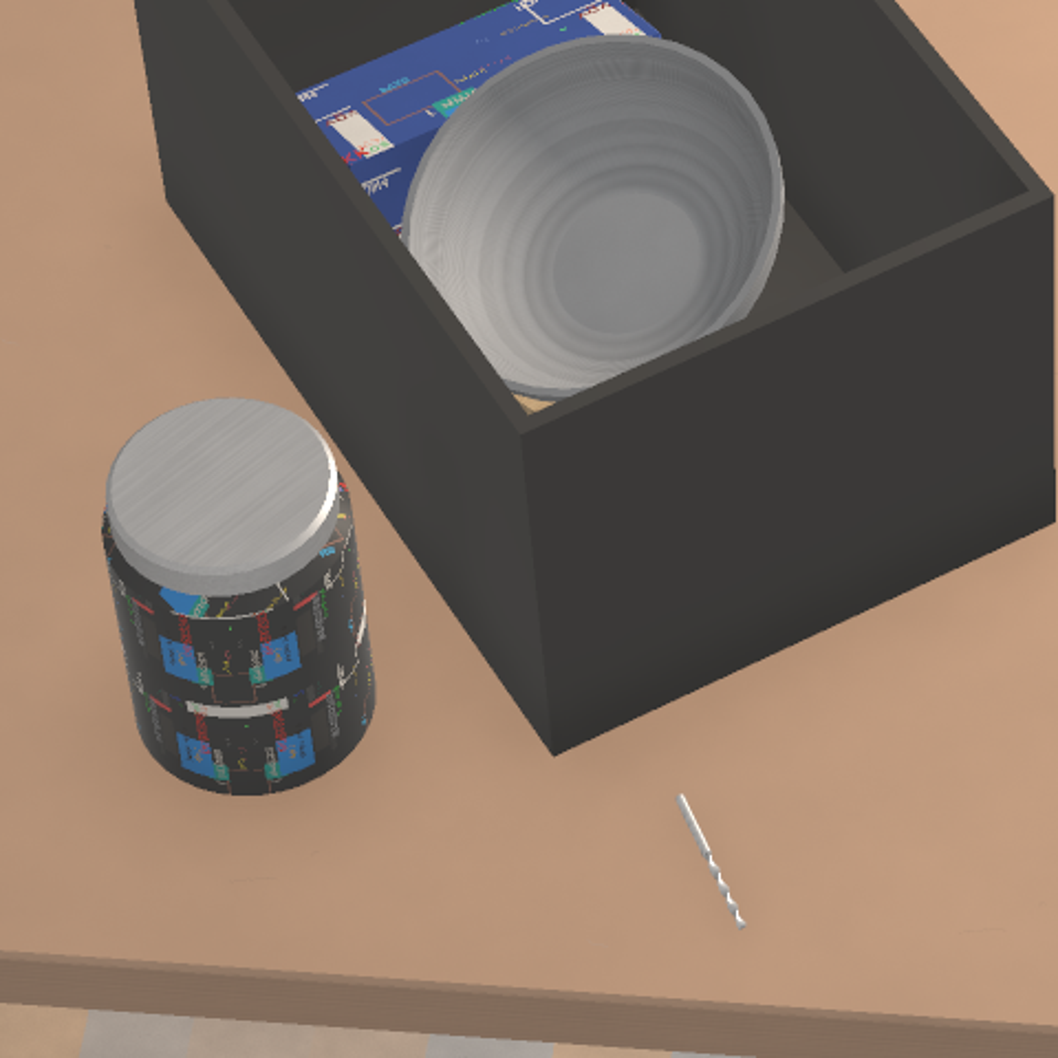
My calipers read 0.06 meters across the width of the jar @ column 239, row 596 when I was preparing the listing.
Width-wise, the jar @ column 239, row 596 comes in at 0.06 meters.
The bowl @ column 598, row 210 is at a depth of 1.66 meters.
